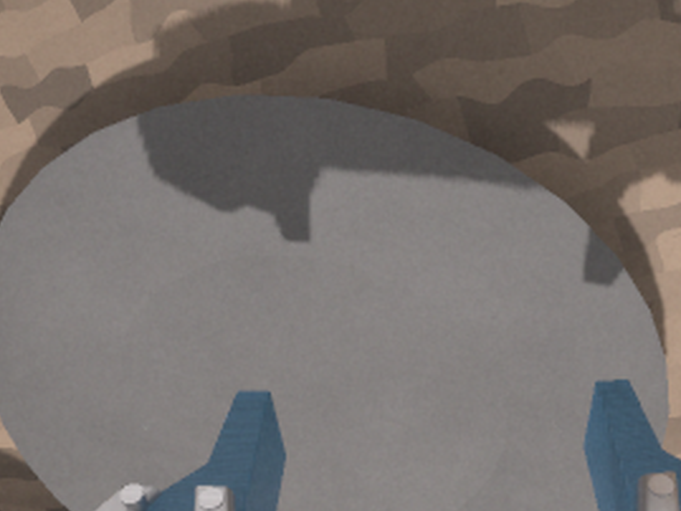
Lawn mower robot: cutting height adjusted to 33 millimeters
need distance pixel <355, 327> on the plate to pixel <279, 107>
Looks like 70 millimeters.
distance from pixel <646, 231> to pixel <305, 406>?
It comes to 114 millimeters.
